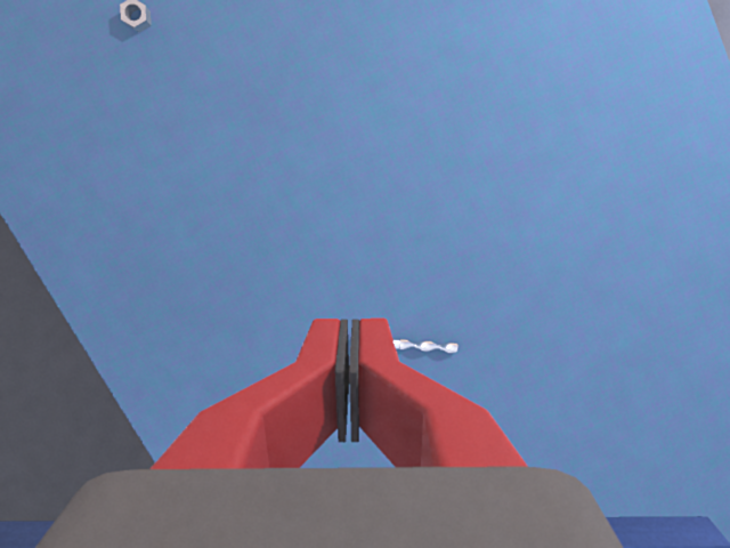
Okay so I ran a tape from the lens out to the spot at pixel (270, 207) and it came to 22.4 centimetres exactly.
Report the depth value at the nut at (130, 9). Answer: about 20.7 centimetres
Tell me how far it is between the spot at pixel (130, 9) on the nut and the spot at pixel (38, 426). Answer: about 80.1 centimetres
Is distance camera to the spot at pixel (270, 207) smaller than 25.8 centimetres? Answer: yes
